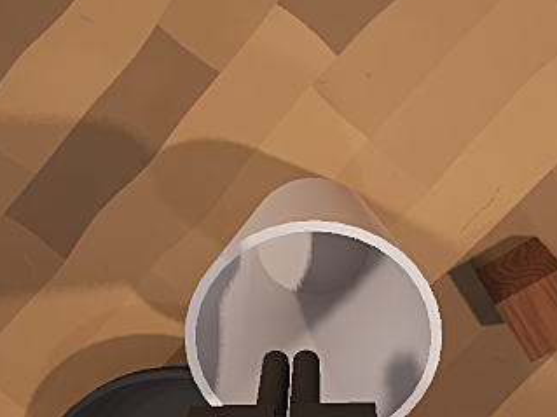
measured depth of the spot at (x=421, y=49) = 9 in.
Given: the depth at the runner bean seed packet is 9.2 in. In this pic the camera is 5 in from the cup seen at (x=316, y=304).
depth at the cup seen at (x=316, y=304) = 5 in.
